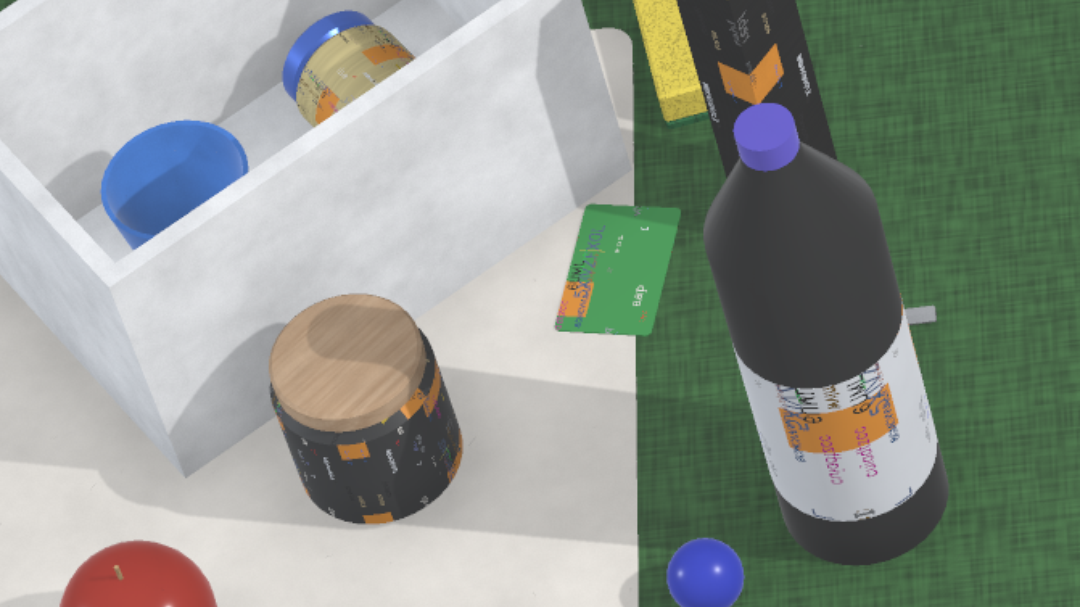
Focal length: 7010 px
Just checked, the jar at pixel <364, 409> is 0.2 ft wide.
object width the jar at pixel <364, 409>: 0.2 ft
